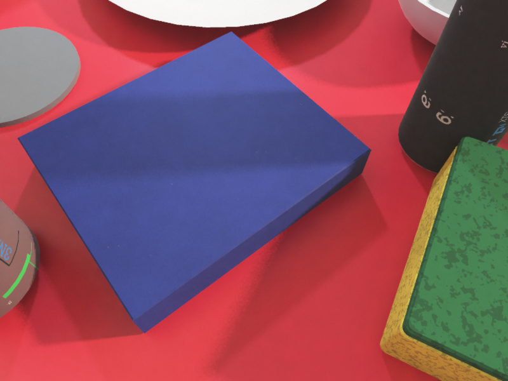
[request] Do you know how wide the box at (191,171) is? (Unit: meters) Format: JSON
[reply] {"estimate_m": 0.148}
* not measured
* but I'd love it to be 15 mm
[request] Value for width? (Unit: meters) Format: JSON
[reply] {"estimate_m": 0.148}
